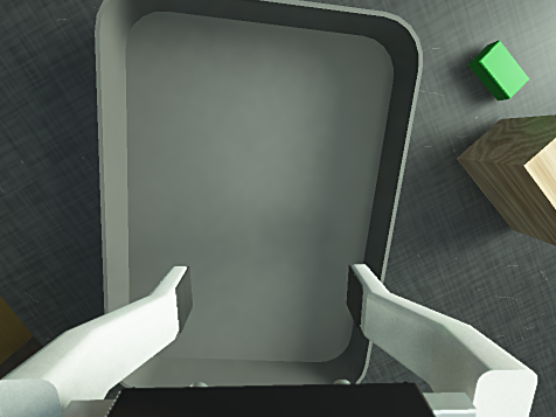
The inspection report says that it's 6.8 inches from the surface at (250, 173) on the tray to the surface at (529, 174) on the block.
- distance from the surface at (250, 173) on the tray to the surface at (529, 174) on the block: 6.8 inches
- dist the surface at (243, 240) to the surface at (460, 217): 6.9 inches
